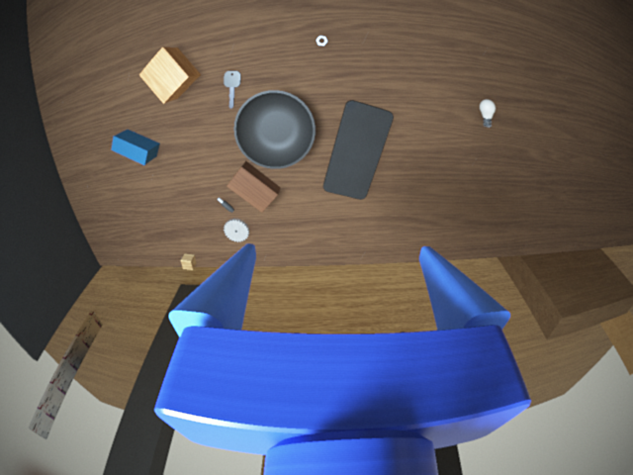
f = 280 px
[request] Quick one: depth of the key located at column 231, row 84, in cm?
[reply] 34.9cm
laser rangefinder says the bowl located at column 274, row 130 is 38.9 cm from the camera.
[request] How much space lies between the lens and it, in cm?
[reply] 38.9cm
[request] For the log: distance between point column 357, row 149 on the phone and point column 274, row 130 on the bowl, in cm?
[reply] 12.5cm
